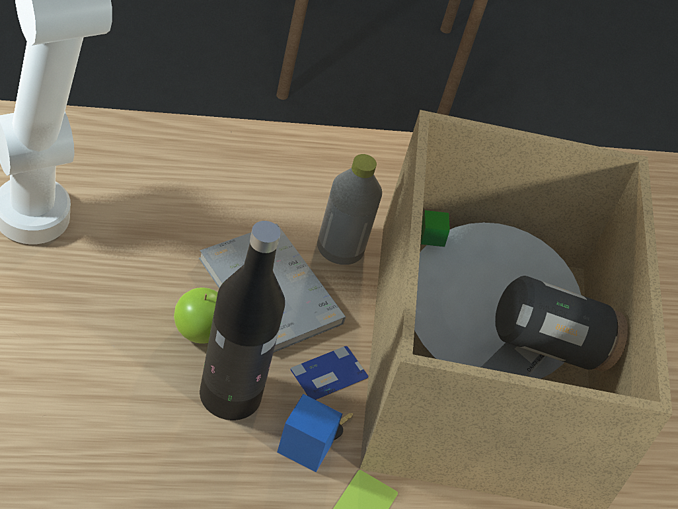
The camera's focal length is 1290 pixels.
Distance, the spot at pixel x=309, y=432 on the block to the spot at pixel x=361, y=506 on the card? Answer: Somewhere around 0.11 m.
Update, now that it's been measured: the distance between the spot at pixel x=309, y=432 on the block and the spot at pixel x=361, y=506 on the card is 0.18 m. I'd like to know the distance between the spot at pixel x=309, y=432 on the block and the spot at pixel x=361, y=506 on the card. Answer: Based on your figure, 0.18 m.
